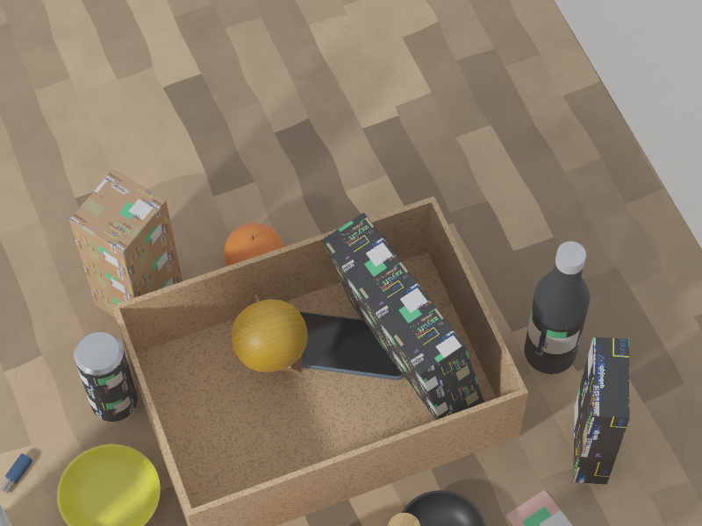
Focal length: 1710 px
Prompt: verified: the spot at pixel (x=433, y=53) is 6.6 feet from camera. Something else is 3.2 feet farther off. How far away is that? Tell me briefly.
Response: That comes to 9.8 feet.

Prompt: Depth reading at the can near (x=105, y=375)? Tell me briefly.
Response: 5.5 feet.

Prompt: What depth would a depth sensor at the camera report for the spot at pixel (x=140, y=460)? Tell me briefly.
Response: That's 5.7 feet.

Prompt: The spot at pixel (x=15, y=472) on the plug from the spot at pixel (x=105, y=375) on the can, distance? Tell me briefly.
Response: Straight line: 0.5 feet.

